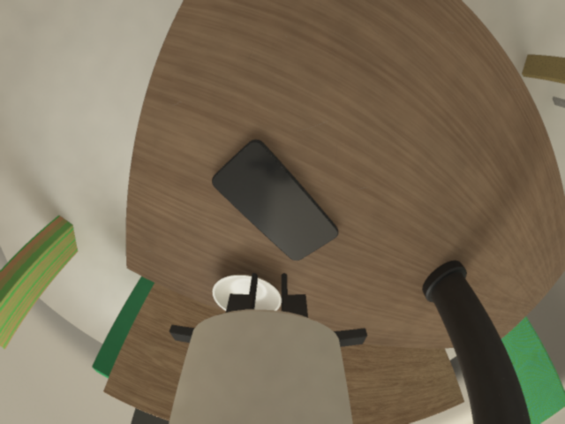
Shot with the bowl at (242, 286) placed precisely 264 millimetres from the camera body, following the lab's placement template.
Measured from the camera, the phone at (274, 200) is 201 millimetres away.
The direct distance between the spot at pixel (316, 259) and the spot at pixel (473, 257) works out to 254 millimetres.
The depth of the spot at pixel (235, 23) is 130 millimetres.
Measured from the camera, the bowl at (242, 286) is 264 millimetres away.
